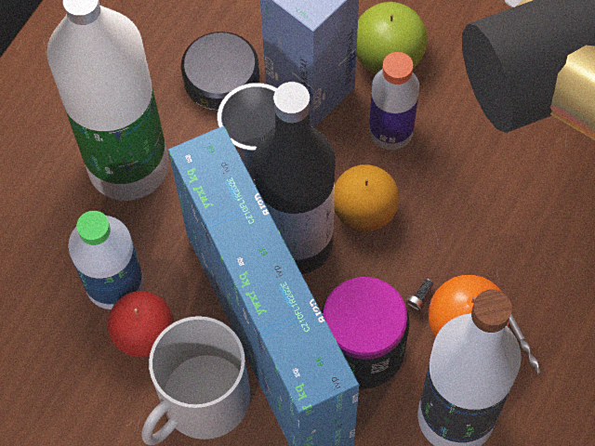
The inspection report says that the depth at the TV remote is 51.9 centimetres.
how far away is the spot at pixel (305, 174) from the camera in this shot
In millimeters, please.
1181 mm
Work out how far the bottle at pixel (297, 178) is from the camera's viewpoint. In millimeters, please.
1183 mm
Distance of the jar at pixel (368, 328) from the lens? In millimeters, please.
1234 mm
